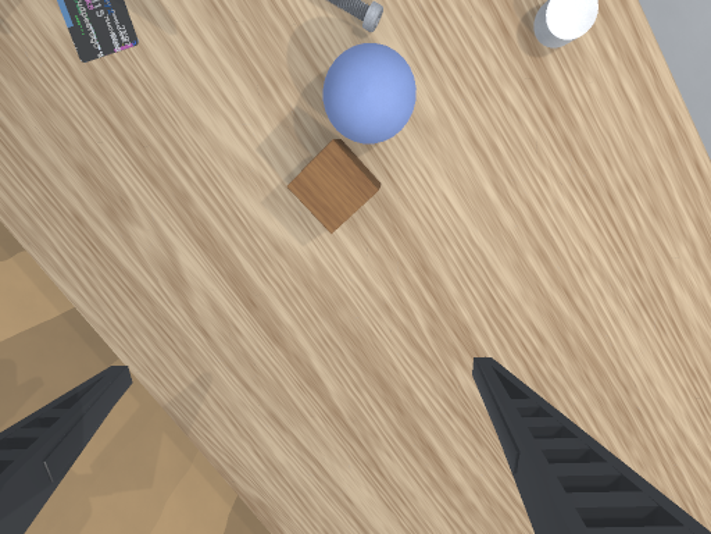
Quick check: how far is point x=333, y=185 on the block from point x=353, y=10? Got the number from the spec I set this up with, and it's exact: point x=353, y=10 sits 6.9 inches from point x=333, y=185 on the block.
6.9 inches.
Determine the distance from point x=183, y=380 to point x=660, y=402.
Approx. 24.9 inches.
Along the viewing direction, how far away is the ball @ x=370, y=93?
Approx. 14.3 inches.
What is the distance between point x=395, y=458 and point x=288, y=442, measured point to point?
Approx. 6.1 inches.
